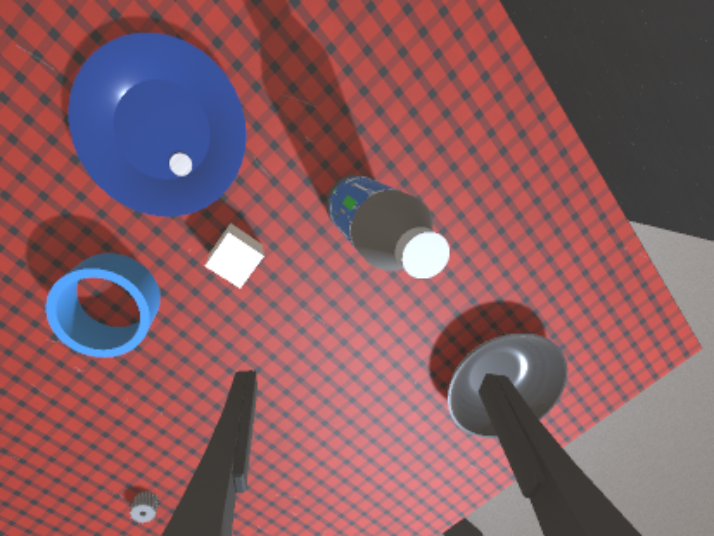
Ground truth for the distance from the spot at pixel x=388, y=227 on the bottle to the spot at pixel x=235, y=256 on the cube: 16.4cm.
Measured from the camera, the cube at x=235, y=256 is 36.4cm away.
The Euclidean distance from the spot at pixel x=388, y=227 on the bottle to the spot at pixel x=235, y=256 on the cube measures 16.4cm.
